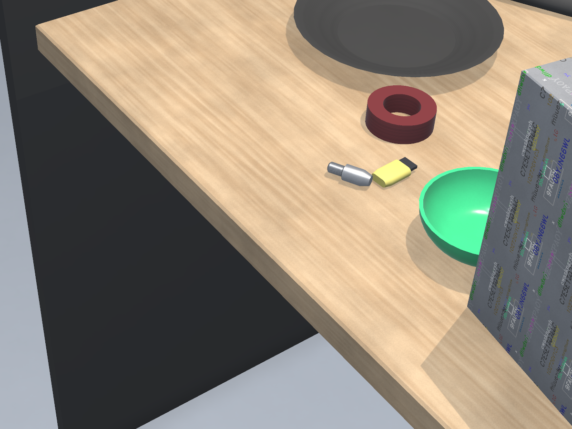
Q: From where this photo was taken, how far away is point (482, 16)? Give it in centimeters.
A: That's 100.7 cm.
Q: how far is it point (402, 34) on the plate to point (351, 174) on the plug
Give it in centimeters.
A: I get 23 cm.
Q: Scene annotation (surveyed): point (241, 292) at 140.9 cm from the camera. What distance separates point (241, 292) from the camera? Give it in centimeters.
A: I'll go with the given 140.9 cm.
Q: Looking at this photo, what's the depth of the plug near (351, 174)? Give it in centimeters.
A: 76.8 cm.
